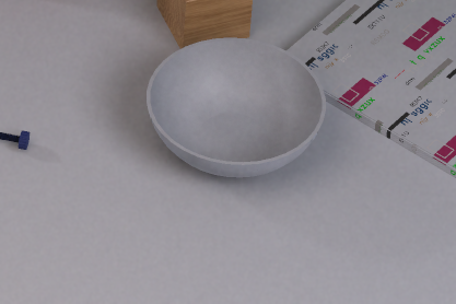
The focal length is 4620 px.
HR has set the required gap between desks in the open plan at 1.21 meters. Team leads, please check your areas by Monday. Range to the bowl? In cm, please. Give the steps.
Physical size ≈ 13.8 cm
Edge pixels: (148, 107), (325, 107)
Apparent size = 325 - 148 = 177 px
Distance = focal length · physical size / apparent size = 4620 · 13.8 / 177 = 360.2 cm
